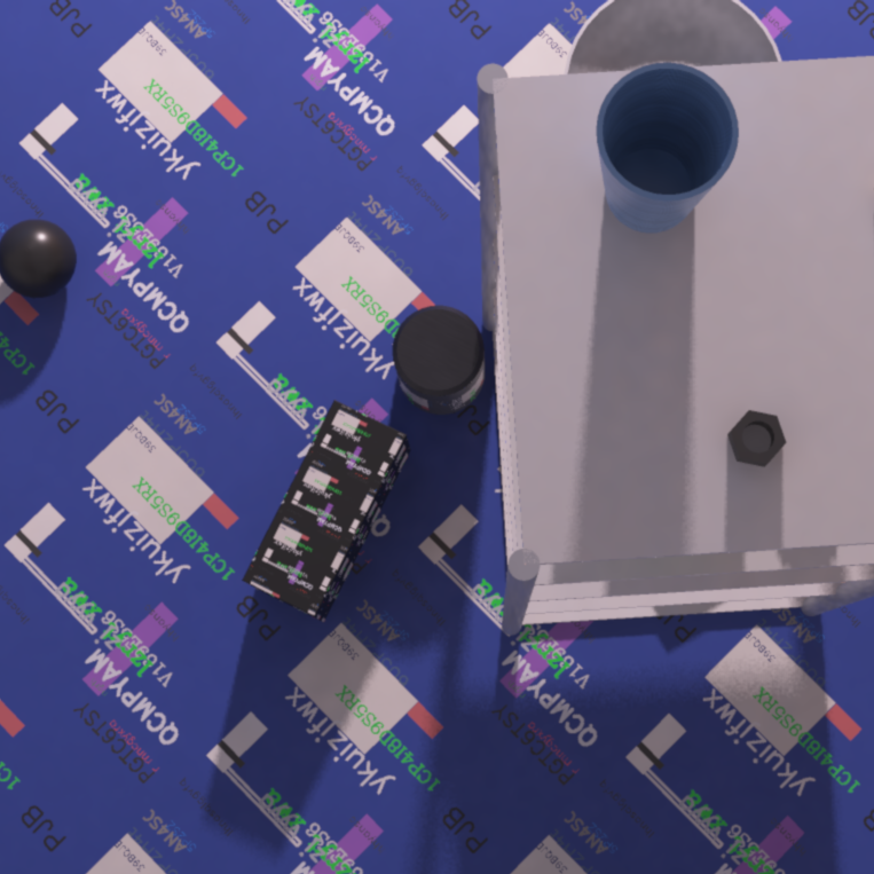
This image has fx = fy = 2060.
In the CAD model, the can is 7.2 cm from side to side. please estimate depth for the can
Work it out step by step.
Physical size = 7.2 cm (from the question)
Edges: (393, 360), (483, 360)
Size in pixels = 483 - 393 = 90 px
Depth = focal length * physical size / size in pixels = 2060 * 7.2 / 90 = 164.8 cm
